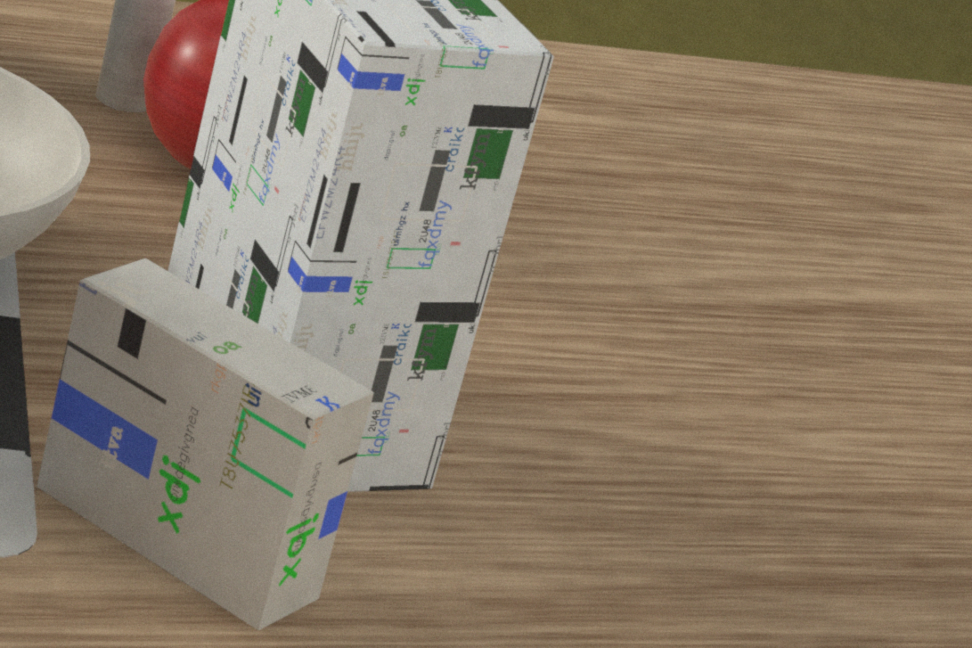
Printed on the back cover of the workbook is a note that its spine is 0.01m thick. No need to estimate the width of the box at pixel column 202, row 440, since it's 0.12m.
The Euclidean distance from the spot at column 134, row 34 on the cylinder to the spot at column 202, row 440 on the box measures 0.42m.
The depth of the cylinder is 1.34m.
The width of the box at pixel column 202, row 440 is 0.12m.
